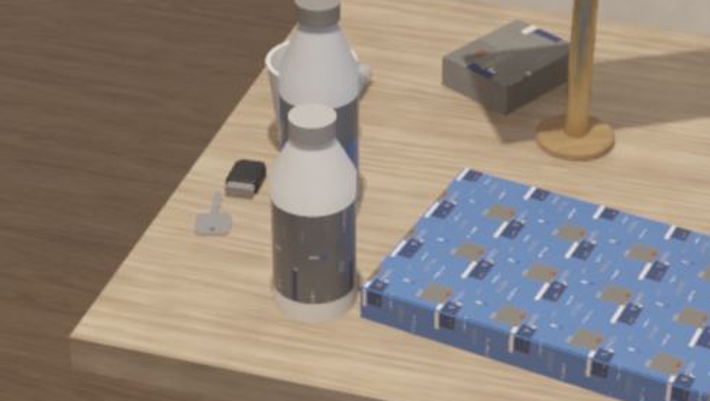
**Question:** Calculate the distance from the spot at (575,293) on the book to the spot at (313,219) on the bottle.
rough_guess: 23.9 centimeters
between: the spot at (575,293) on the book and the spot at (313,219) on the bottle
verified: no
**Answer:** Around 17.7 centimeters.

